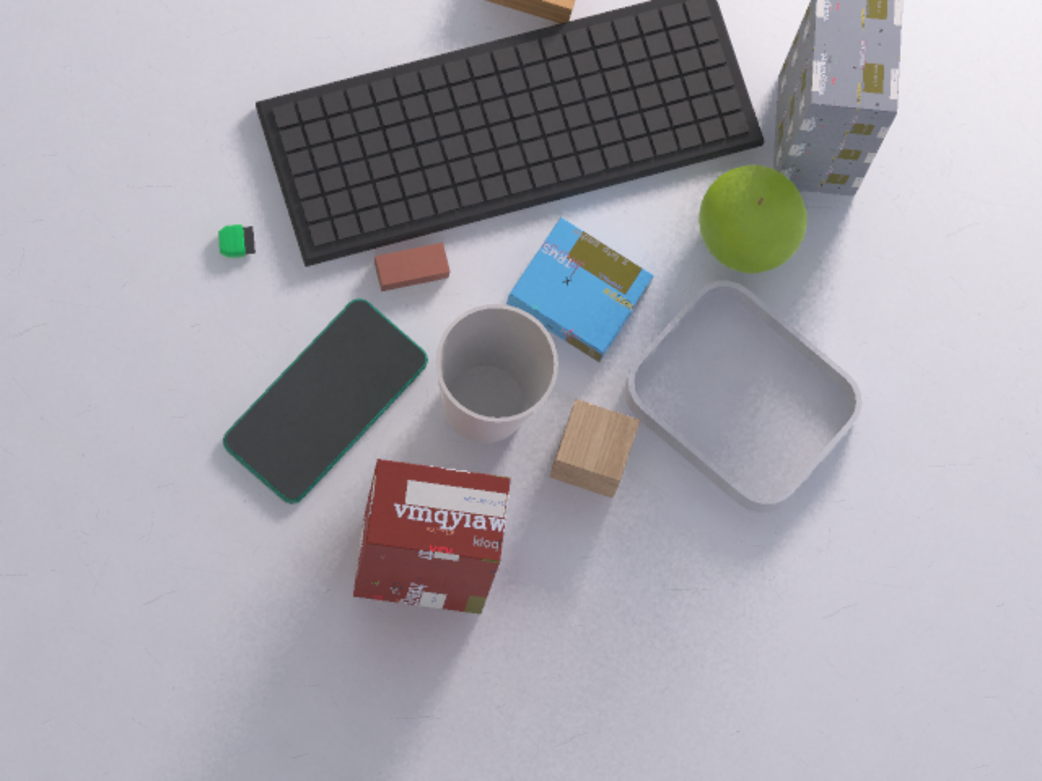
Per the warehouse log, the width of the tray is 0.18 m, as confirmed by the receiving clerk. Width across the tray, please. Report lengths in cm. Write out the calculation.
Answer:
Physical size: about 18.0 cm (from the question)
So the width is 18.0 cm.
